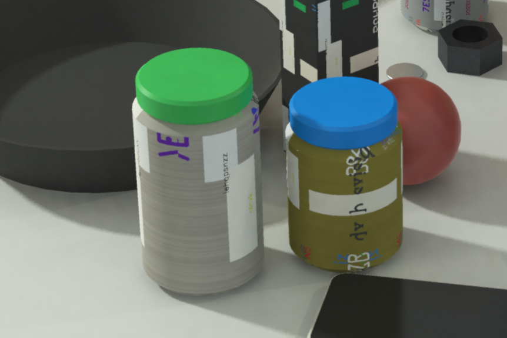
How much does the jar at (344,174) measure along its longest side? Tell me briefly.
Roughly 0.11m at its longest.
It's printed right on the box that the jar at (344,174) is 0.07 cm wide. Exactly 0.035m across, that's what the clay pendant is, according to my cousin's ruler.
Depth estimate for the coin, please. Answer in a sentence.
The depth is 1.69m.
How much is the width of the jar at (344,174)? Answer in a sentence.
About 0.07m, going by the photo. Is 0.07 cm a typo?
